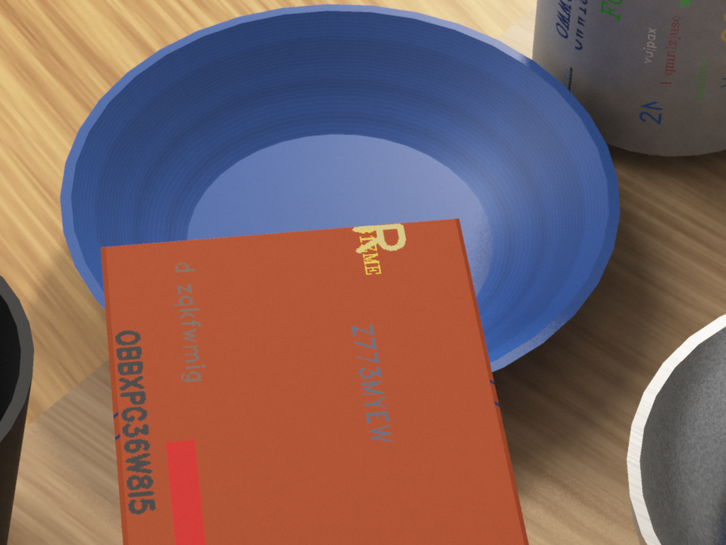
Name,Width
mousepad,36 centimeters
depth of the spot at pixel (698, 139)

70.1 centimeters

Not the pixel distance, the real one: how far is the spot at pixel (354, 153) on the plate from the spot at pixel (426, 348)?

33 centimeters

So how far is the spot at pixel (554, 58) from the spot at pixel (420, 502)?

36.2 centimeters

